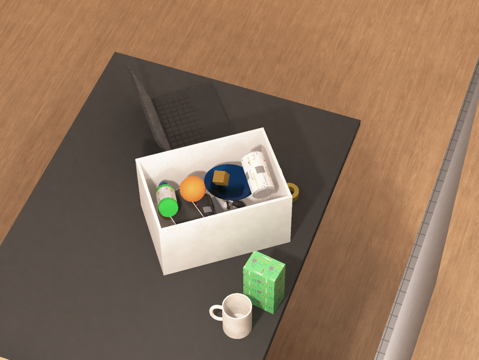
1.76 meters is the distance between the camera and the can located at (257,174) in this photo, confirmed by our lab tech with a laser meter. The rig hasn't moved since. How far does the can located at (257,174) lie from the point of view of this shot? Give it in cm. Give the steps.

Depth: about 176.0 cm (your figure)
So the depth is 176.0 cm.
